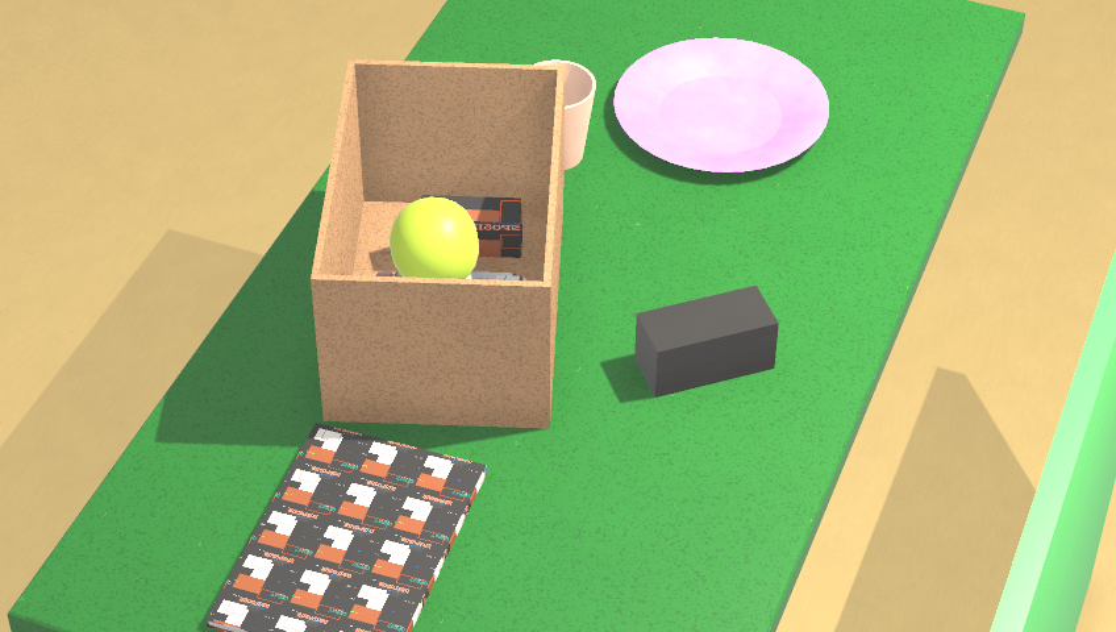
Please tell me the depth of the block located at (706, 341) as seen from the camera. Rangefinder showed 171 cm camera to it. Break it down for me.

Distance from the camera ≈ 171.0 cm (given)
There's nothing to calculate: the depth is 171.0 cm.
